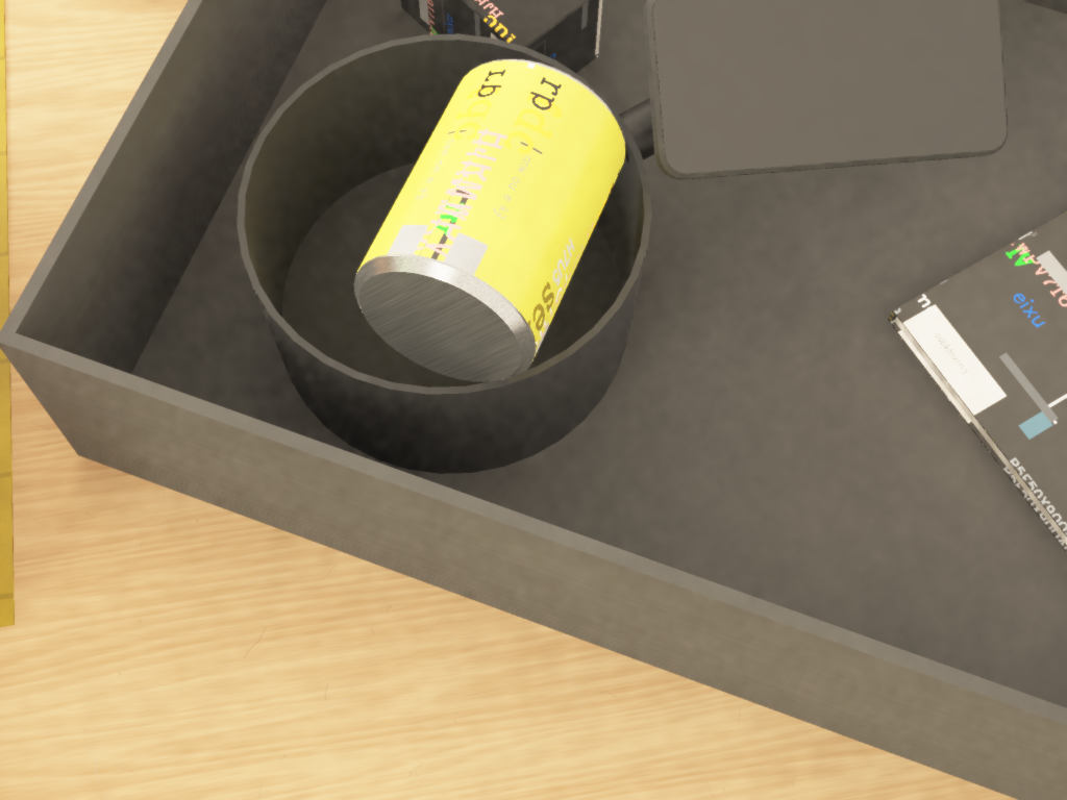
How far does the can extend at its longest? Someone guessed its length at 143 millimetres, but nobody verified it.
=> About 126 millimetres.
